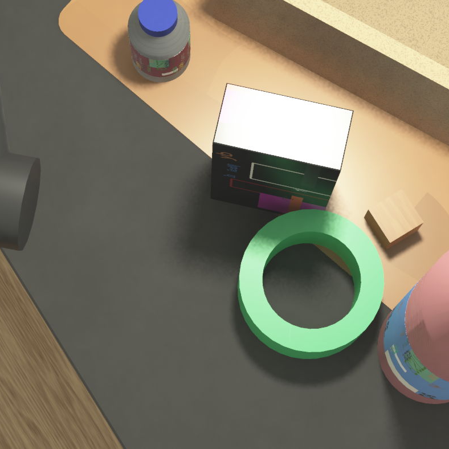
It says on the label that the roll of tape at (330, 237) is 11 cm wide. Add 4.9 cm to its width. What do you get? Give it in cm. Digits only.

15.9

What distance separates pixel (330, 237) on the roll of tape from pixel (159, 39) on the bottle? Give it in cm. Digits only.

20.1

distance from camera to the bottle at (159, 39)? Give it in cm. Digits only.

109.7

